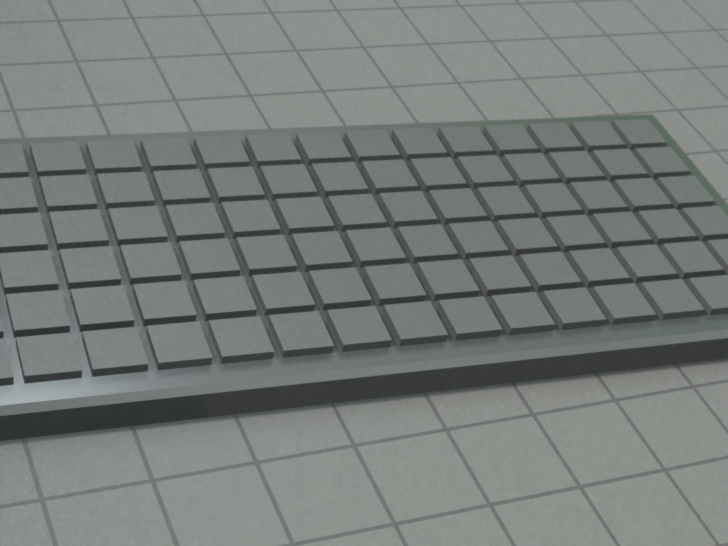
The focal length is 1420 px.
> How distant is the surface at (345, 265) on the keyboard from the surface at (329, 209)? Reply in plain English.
Around 3.2 cm, point to point.
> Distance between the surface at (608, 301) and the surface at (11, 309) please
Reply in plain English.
Roughly 19.2 cm in a straight line.
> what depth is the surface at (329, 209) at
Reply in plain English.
It's about 48.6 cm away.
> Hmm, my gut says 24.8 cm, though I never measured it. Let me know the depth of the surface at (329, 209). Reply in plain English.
The surface at (329, 209) sits about 48.6 cm away.
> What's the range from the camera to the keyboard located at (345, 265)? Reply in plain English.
Looks like 46.2 cm.
